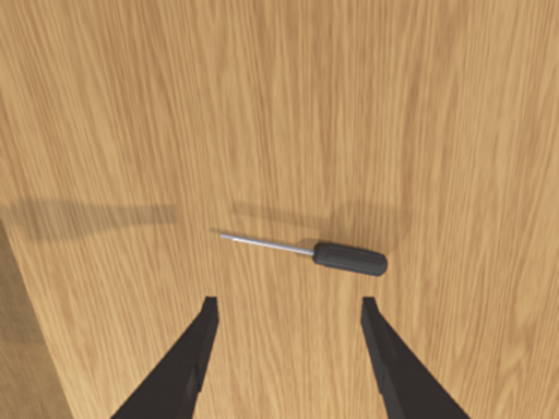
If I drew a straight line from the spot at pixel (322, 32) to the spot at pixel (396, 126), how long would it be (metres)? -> ~0.079 m
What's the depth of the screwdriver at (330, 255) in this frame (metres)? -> ~0.276 m
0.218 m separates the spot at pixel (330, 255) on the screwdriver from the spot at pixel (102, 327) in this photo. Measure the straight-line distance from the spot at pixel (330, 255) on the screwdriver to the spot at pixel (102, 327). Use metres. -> 0.218 m
